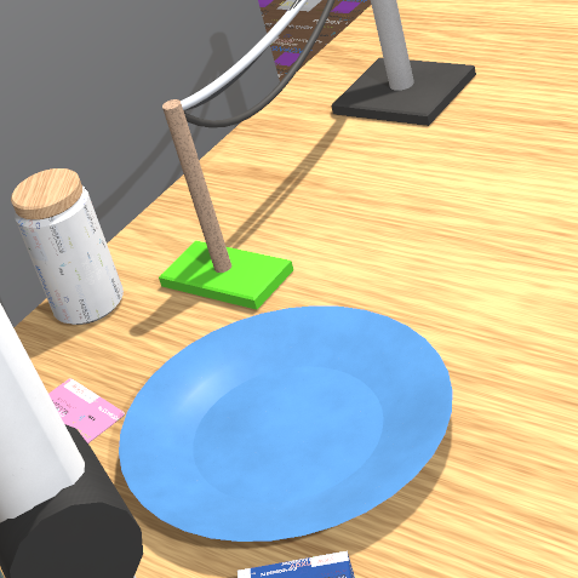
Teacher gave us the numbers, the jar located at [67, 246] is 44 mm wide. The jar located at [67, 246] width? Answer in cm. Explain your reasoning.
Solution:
Physical size = 4.4 cm, as given
Answer: 4.4 cm
